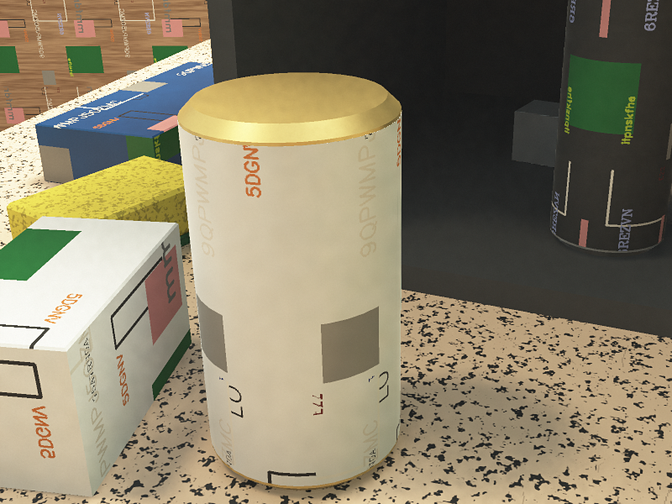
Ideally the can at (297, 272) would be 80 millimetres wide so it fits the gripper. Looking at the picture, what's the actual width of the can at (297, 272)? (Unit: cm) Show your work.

Depth ≈ 26.9 cm
Endpoints: (194, 281), (400, 281)
Size in the image = 400 - 194 = 206 px
Focal length ≈ 880 px
True size = depth · size in the image / focal length = 26.9 · 206 / 880 = 6.3 cm
